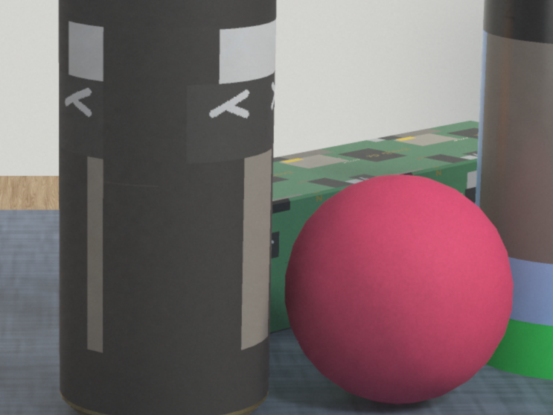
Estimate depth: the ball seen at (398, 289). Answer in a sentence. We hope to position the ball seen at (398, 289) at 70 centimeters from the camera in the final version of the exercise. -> The depth of the ball seen at (398, 289) is 52 centimeters.
